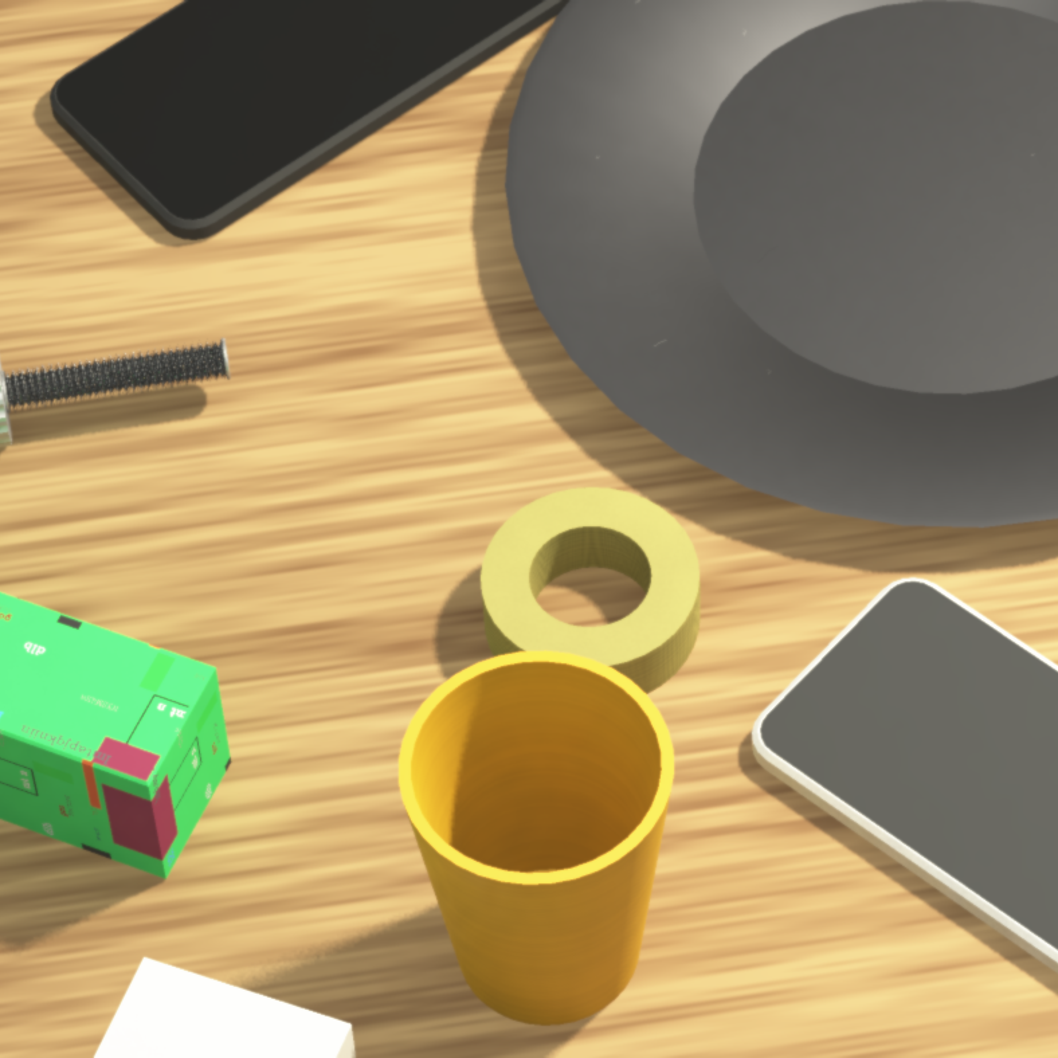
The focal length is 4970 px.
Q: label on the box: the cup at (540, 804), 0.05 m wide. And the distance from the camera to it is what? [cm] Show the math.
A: Actual span ≈ 5.0 cm (your figure)
Edges: (408, 811), (657, 859)
Span in the image = √((657 - 408)² + (859 - 811)²) = 254 px
Distance from the camera = focal length × actual span / span in the image = 4970 × 5.0 / 254 = 97.8 cm
